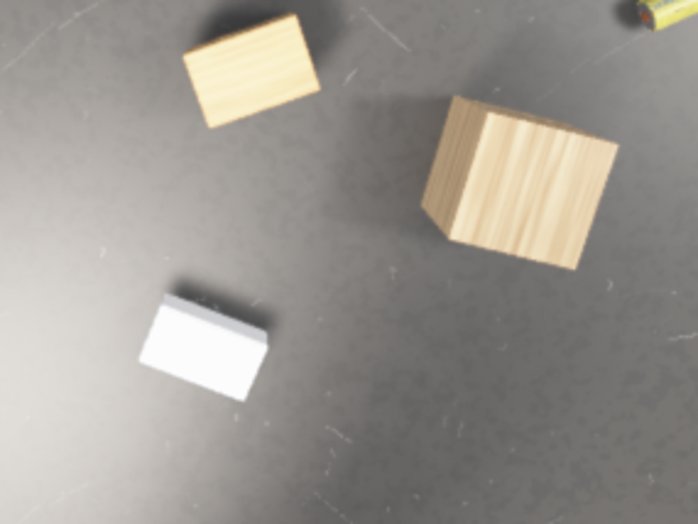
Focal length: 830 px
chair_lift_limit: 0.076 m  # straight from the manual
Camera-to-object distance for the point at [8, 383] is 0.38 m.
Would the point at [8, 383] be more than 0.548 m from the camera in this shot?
No.
